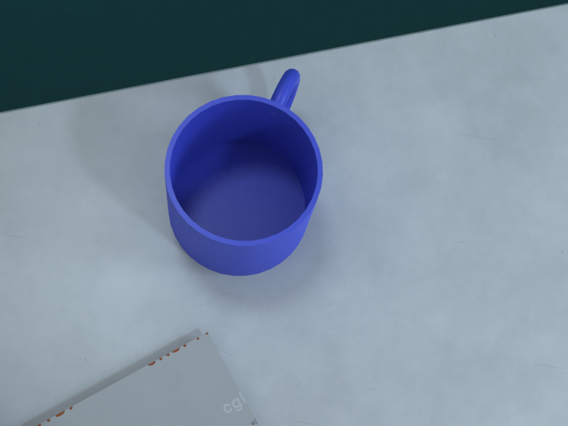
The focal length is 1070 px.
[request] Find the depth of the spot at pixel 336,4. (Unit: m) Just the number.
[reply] 1.52
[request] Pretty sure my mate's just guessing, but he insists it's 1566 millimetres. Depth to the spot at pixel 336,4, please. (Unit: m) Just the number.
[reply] 1.52
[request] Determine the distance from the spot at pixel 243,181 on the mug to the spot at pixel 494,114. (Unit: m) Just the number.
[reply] 0.178
